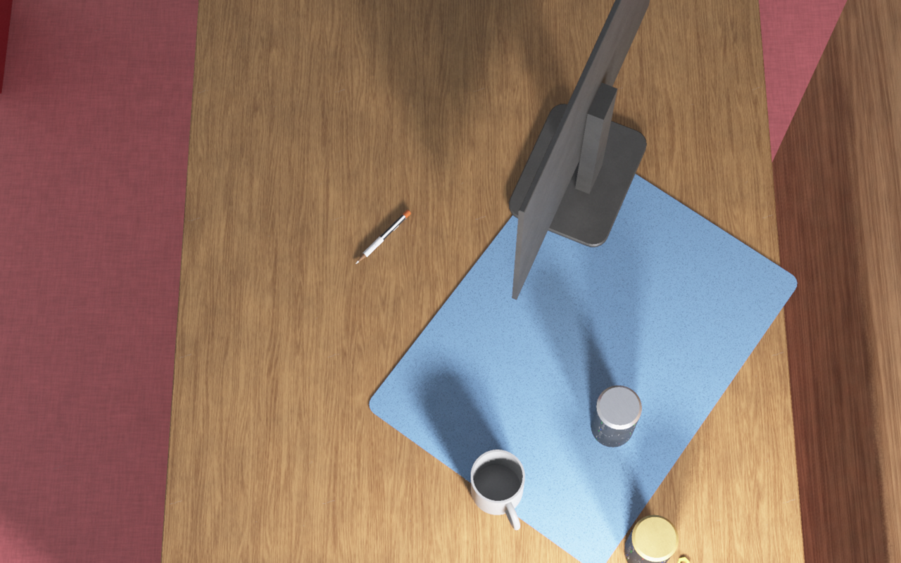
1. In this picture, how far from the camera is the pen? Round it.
235 centimeters
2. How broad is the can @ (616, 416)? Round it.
6 centimeters
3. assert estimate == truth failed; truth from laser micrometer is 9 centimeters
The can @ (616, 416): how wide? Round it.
9 centimeters
